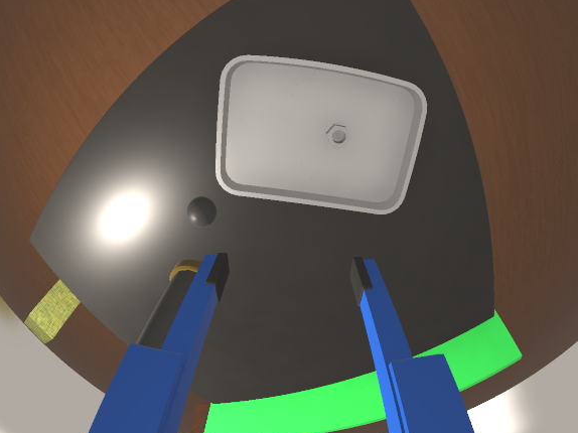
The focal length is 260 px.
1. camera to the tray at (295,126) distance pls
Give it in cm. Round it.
About 31cm
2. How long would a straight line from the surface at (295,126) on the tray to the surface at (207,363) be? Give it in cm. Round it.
About 59cm
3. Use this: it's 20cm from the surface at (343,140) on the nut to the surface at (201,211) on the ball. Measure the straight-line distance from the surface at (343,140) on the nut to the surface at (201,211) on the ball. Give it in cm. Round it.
20cm
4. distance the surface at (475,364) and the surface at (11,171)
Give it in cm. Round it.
About 254cm
